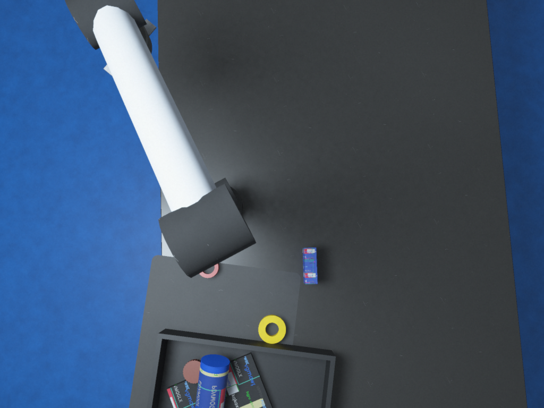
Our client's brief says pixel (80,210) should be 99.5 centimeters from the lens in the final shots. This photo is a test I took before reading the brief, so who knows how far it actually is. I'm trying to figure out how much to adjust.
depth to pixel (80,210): 203.5 centimeters
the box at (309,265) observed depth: 109.7 centimeters
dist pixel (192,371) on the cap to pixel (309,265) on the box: 36.2 centimeters
